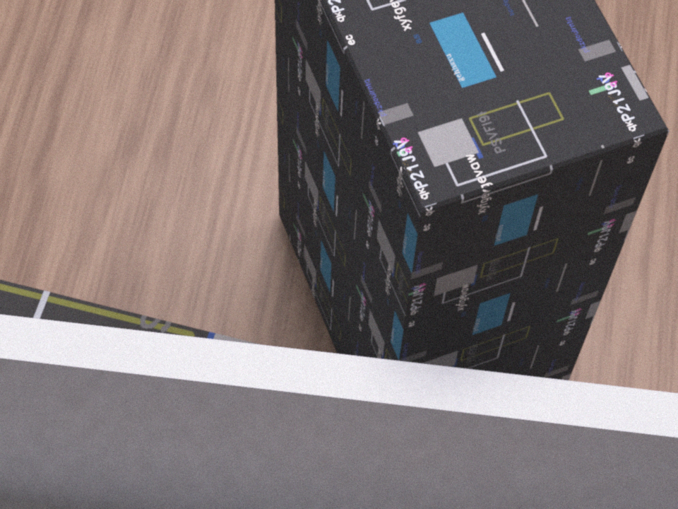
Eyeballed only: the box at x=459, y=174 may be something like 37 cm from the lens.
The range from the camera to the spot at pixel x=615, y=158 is 36.3 cm.
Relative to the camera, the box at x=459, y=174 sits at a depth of 35.3 cm.
